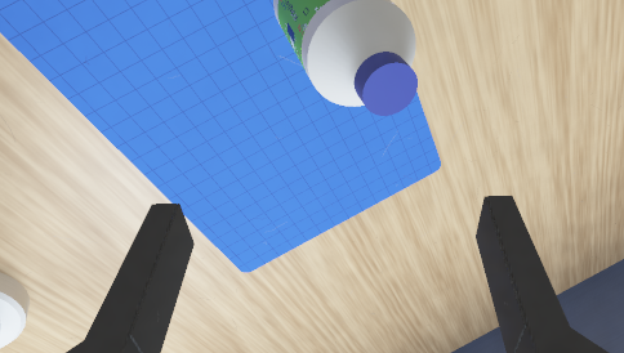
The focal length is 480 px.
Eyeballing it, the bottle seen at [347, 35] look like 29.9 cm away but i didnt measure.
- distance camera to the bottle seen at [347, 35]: 24.2 cm
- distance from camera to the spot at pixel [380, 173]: 45.4 cm
